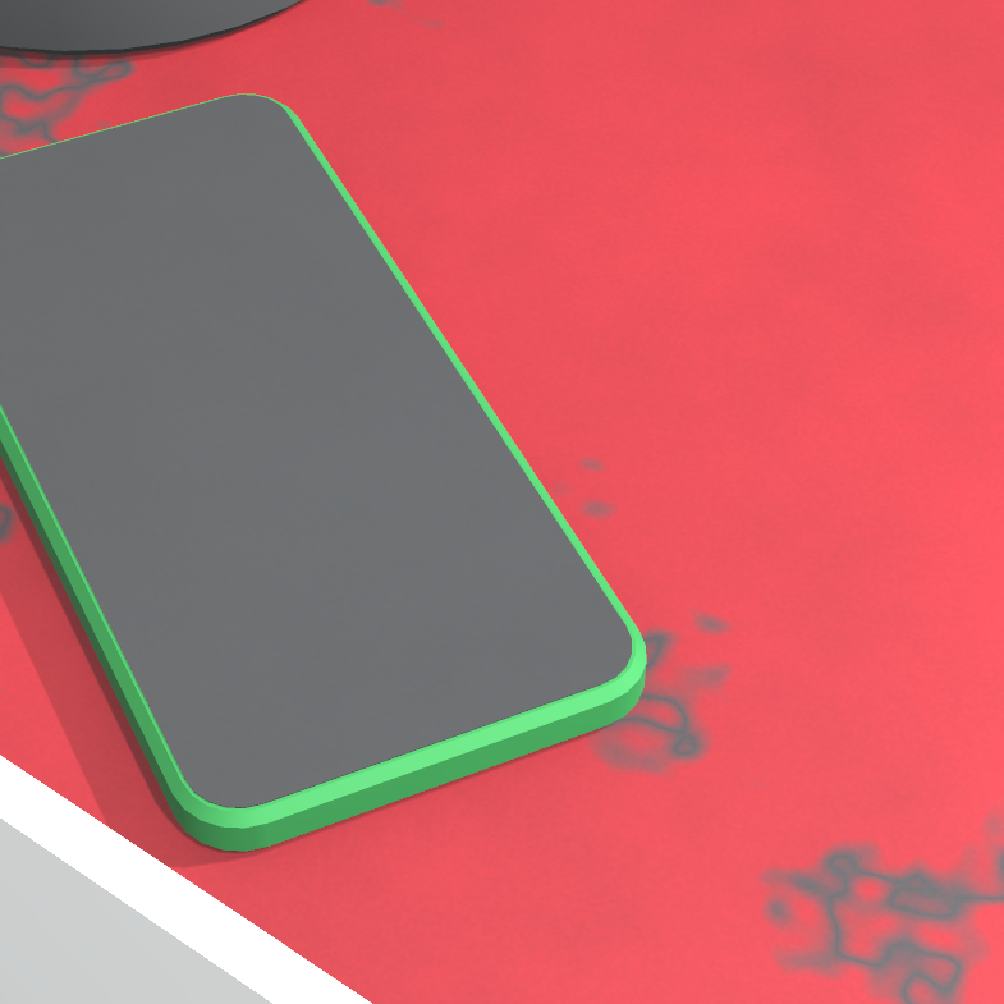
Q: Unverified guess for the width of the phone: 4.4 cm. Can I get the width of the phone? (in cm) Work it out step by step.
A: Depth ~ 41.3 cm
Endpoints: (50, 556), (458, 360)
Size in pixels = sqrt((458 - 50)**2 + (556 - 360)**2) = 453 px
Focal length ~ 2830 px
True size = depth * size in pixels / focal length = 41.3 * 453 / 2830 = 6.6 cm
